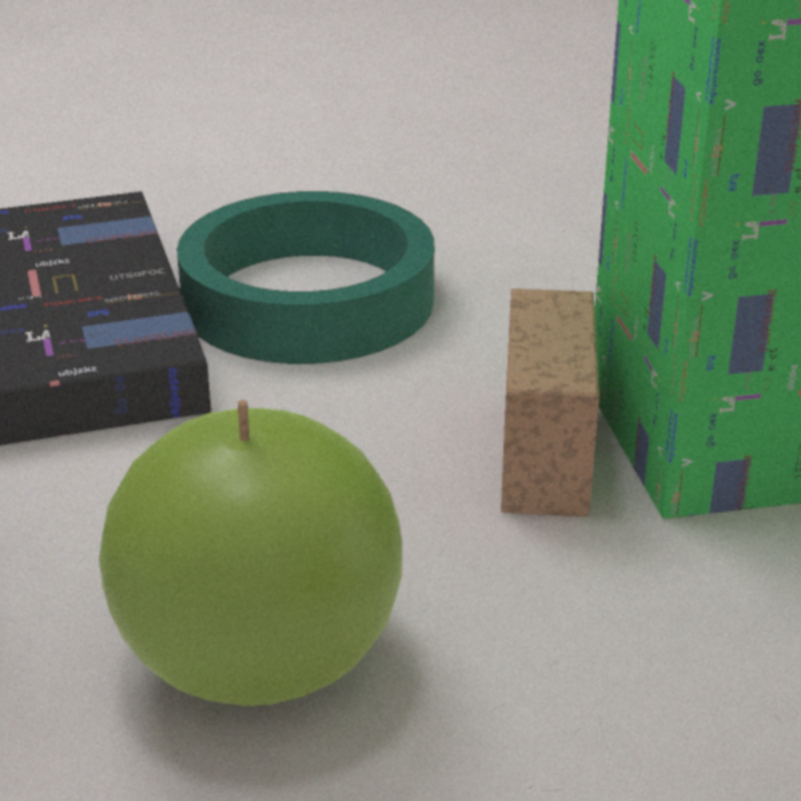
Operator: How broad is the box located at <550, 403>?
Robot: Around 26 mm
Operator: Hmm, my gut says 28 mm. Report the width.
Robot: Around 26 mm
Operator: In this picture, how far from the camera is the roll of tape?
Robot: Around 522 mm
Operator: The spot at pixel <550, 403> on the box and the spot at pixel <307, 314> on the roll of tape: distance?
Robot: Around 119 mm
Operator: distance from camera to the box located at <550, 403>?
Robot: Around 433 mm
